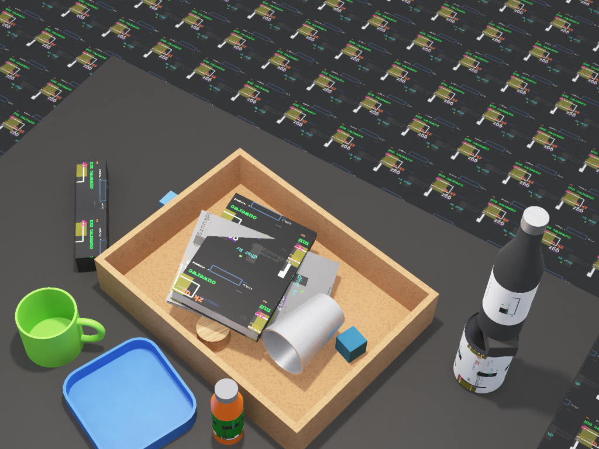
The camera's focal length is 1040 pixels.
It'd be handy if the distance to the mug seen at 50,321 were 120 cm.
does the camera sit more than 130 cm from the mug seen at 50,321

Yes.

